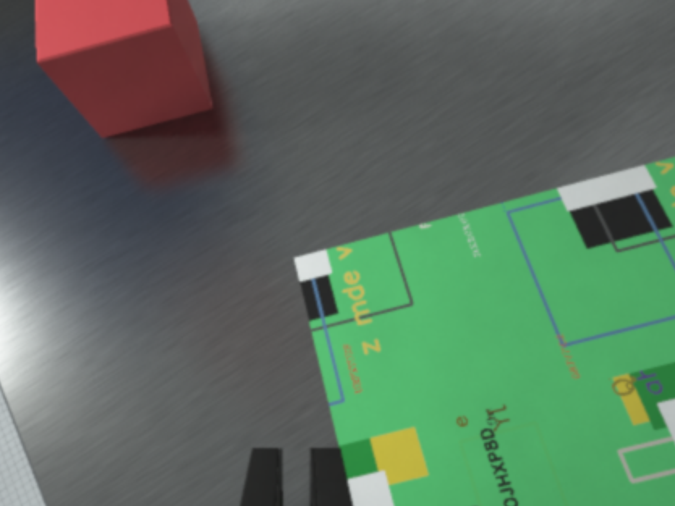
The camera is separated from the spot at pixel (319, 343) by 19.6 centimeters.
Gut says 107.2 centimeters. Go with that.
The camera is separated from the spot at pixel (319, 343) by 19.6 centimeters.
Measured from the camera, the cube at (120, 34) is 20.3 centimeters away.
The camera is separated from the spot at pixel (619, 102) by 23.6 centimeters.
